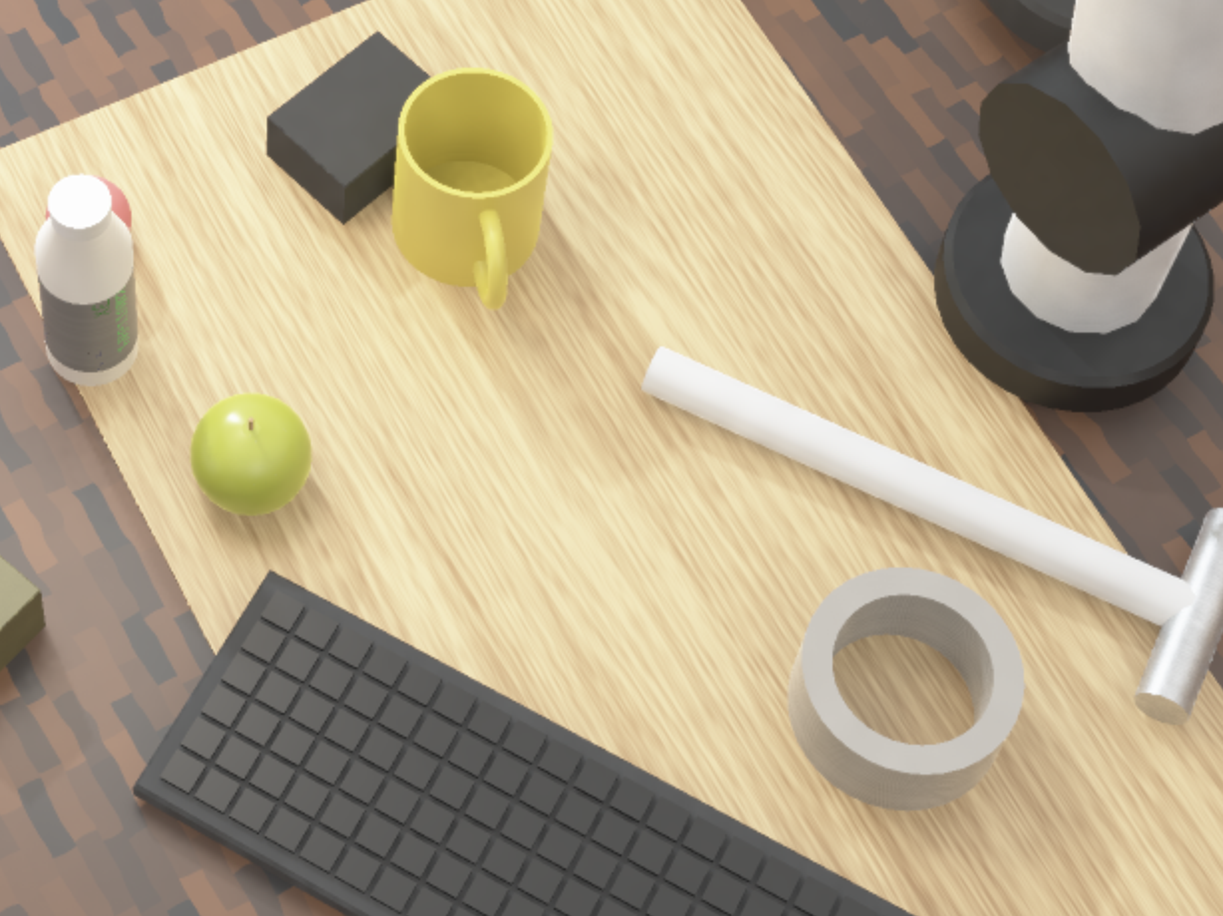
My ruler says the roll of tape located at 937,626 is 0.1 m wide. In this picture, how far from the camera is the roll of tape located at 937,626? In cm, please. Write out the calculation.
True size = 10.0 cm (from the question)
Edge pixels: (801, 648), (1009, 730)
Size in pixels = √((1009 - 801)² + (730 - 648)²) = 224 px
Focal length ≈ 3110 px
Depth = focal length · true size / size in pixels = 3110 · 10.0 / 224 = 138.8 cm
